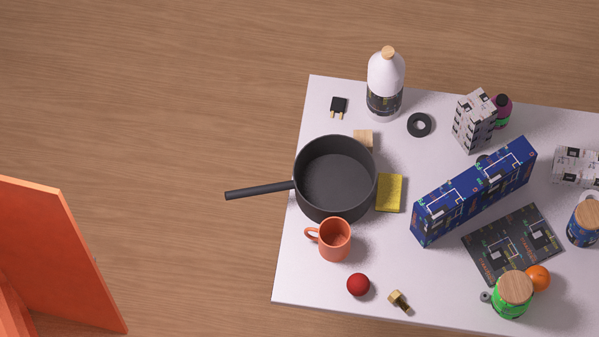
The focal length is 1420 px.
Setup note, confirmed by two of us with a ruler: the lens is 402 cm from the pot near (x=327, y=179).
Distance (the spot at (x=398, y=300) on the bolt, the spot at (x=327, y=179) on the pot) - 41 cm
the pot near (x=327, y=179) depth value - 402 cm
